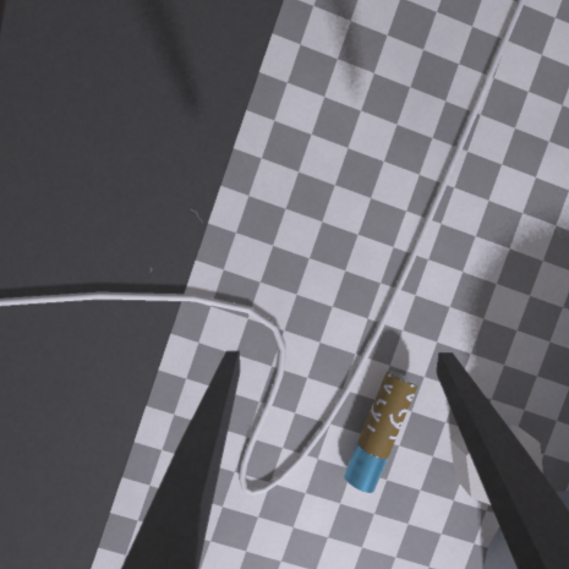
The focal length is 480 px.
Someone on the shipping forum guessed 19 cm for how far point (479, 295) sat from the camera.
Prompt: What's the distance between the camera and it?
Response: Roughly 21.2 cm

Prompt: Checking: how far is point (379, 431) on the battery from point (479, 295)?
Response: Roughly 7.4 cm

